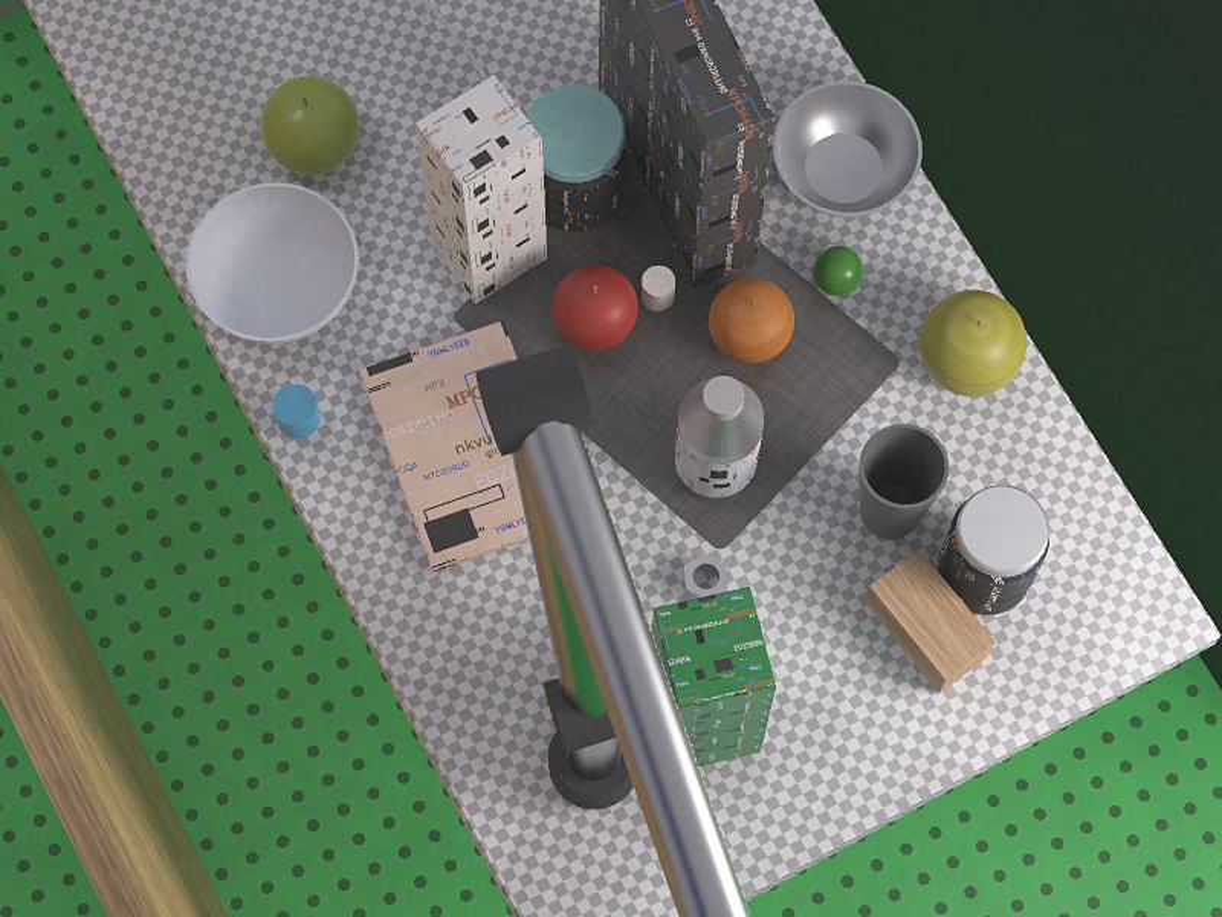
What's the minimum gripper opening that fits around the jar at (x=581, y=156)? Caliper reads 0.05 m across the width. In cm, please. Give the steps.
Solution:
True span = 5.0 cm (as stated)
Answer: 5.0 cm
